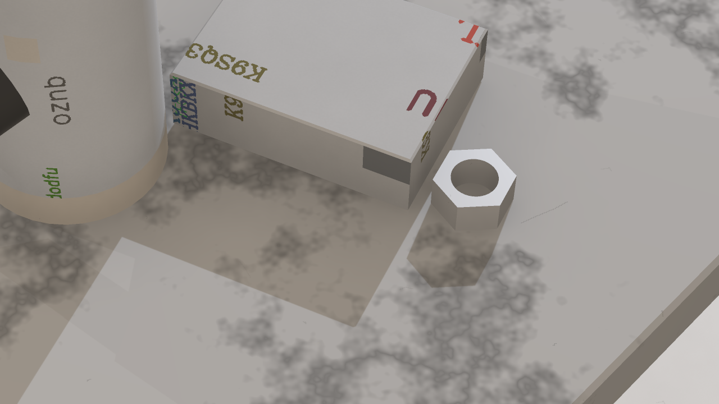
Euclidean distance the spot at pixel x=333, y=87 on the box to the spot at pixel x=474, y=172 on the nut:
2.3 in
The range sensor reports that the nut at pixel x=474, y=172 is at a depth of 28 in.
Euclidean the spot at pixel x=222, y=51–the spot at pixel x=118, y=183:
2.5 in
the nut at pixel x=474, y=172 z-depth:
28 in
